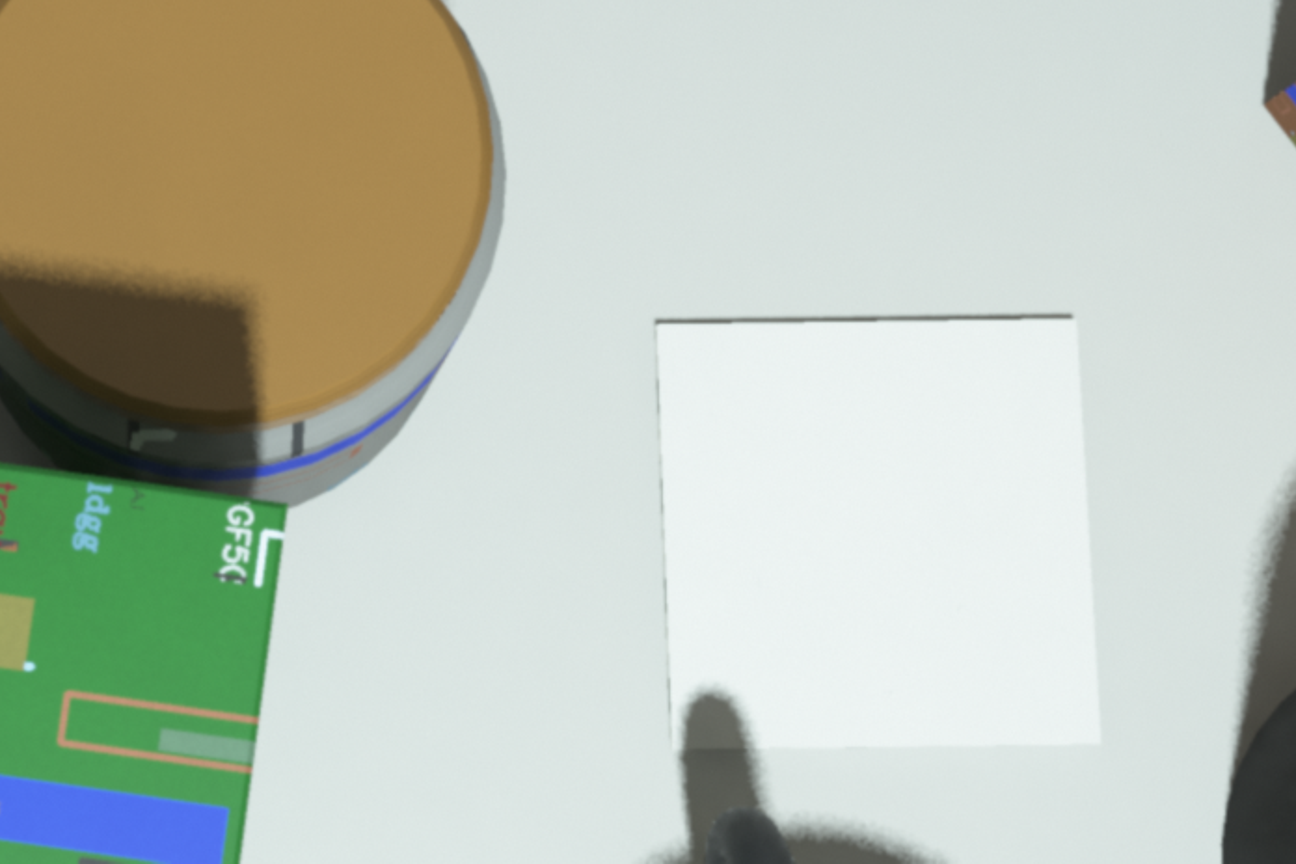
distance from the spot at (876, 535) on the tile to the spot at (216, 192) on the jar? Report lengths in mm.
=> Around 179mm
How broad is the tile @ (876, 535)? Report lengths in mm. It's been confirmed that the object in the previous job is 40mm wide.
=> Around 74mm
